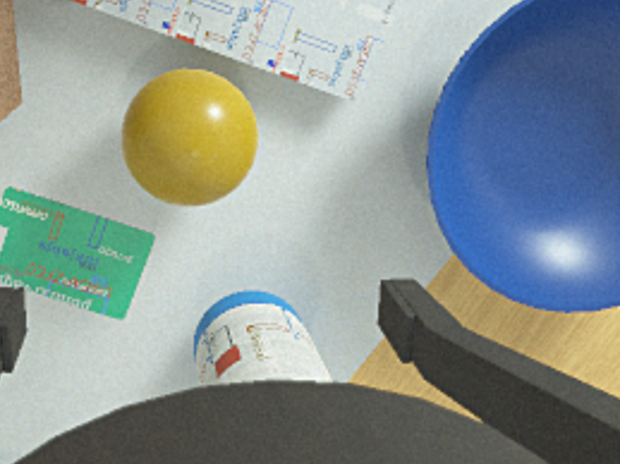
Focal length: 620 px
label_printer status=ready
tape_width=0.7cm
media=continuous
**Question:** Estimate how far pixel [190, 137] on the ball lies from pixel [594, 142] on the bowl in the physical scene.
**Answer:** 24.1cm.

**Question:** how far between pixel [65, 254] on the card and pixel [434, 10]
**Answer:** 23.9cm.

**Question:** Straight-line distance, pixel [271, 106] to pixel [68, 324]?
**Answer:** 16.7cm.

